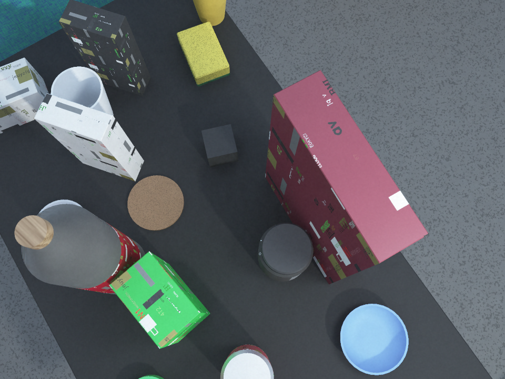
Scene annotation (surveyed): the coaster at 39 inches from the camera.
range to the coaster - 39 inches
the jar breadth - 3.7 inches
